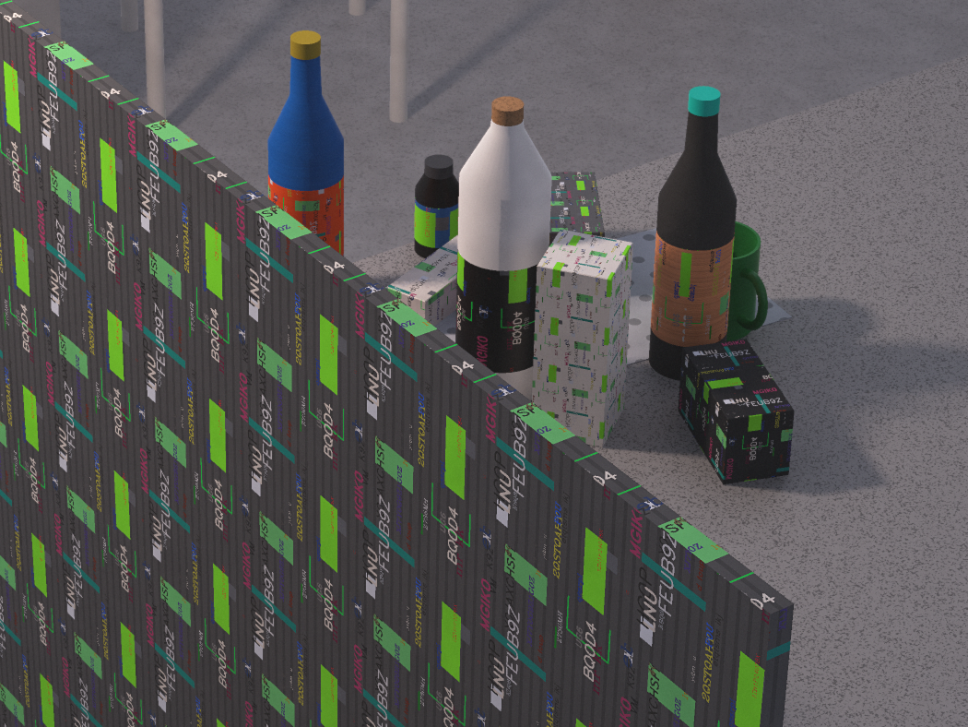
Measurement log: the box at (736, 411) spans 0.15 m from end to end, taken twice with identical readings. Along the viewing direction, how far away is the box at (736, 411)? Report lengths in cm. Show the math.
Physical size ≈ 15.0 cm (given)
Endpoints: (696, 346), (776, 476)
Apparent size = √((776 - 696)² + (476 - 346)²) = 153 px
Focal length ≈ 3260 px
Depth = focal length · physical size / apparent size = 3260 · 15.0 / 153 = 319.6 cm
